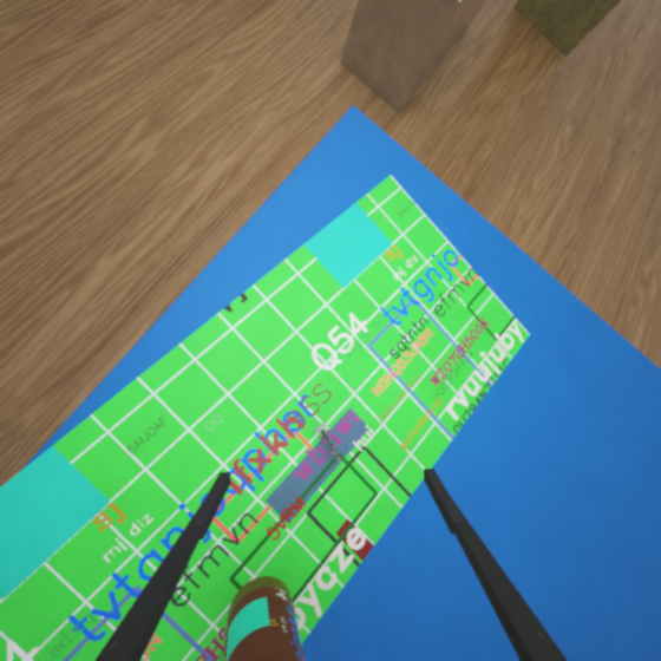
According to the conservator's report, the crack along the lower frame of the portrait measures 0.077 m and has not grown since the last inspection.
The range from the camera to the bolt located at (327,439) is 0.296 m.
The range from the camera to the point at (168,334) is 0.282 m.
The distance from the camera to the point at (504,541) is 0.336 m.
